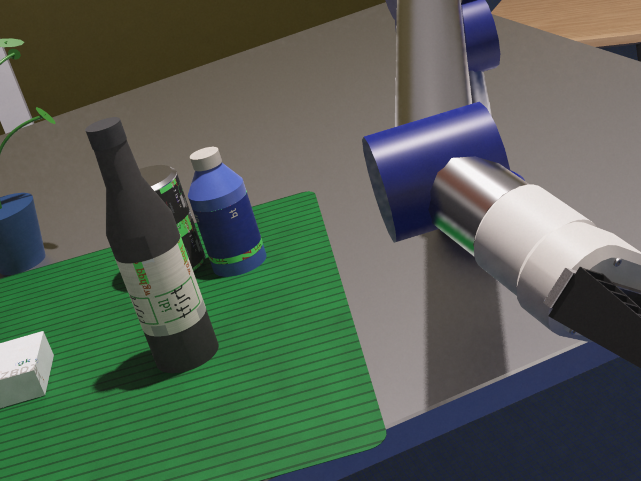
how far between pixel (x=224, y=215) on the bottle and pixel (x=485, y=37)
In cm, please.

31.2 cm

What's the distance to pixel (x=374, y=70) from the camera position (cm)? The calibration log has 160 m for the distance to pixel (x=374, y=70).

160 m can't be right. It looks like about 158.3 cm.

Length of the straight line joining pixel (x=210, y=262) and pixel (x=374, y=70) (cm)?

60.2 cm

